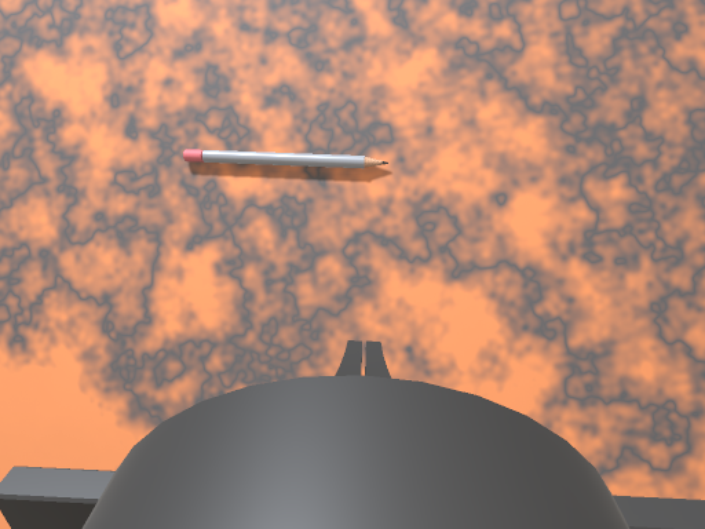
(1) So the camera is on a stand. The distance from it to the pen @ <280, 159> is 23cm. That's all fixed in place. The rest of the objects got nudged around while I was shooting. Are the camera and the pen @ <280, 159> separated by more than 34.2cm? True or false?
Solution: false
